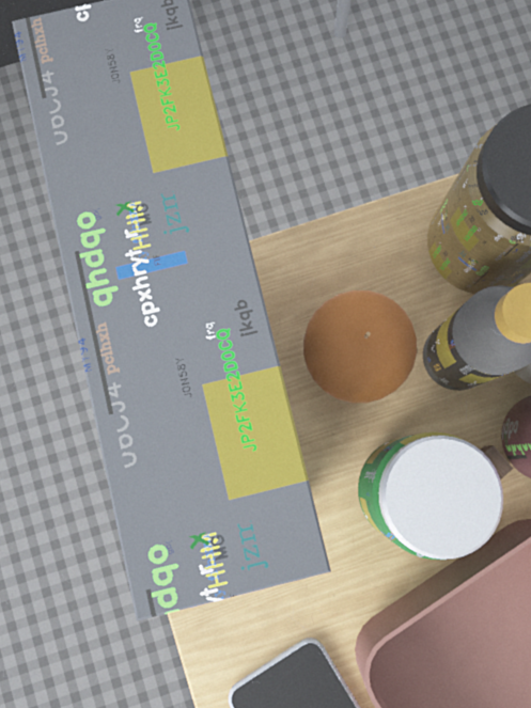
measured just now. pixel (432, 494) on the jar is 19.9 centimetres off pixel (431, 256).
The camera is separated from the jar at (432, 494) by 36.6 centimetres.
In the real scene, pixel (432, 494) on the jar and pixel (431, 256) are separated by 19.9 centimetres, point to point.
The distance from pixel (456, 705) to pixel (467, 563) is 10.1 centimetres.
